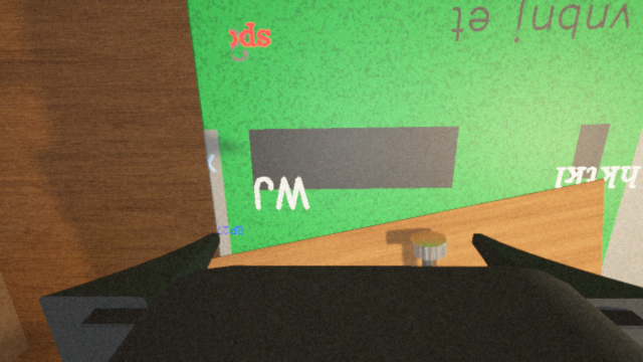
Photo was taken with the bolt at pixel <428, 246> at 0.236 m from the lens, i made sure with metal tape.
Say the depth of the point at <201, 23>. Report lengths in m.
Depth: 0.219 m.
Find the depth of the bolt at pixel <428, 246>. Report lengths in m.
It's 0.236 m, as stated.
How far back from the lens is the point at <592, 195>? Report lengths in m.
0.25 m from the camera.
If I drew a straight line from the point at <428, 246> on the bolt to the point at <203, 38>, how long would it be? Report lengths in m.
0.23 m
